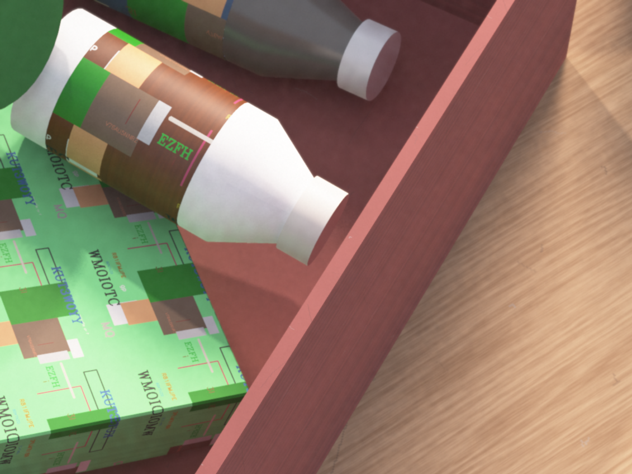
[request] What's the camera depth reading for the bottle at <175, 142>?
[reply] 643 mm.
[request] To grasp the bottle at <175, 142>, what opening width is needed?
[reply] 50 mm.
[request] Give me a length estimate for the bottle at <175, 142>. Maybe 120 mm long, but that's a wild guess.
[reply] 118 mm.
